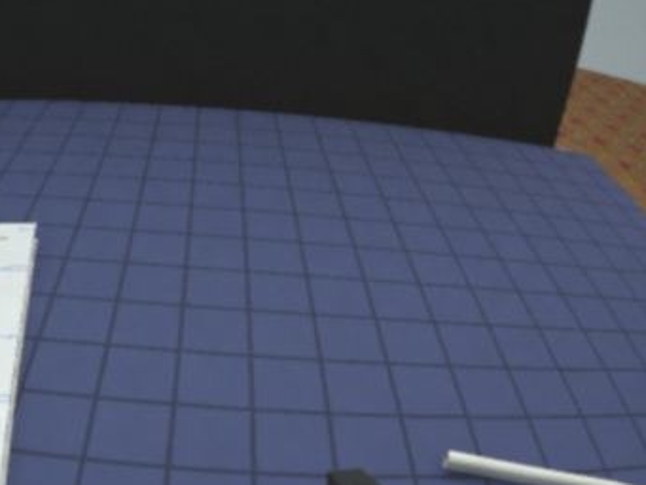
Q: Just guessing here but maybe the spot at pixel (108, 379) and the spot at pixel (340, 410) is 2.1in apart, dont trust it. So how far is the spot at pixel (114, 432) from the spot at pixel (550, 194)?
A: 14.5in.
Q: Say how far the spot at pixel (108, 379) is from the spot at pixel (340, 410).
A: 3.7in.
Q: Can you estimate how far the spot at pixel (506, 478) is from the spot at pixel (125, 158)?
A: 11.8in.
